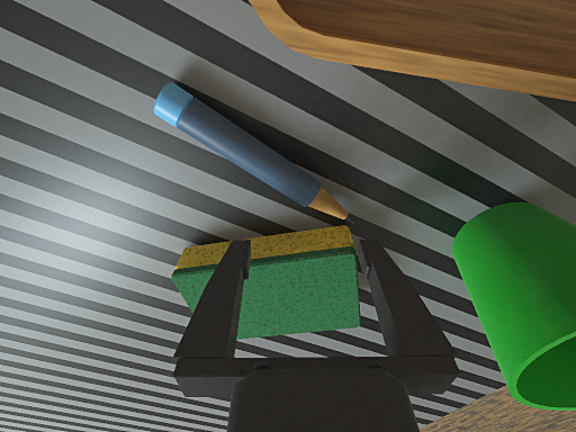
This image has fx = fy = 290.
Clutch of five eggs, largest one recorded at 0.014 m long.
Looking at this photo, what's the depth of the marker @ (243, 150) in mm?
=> 127
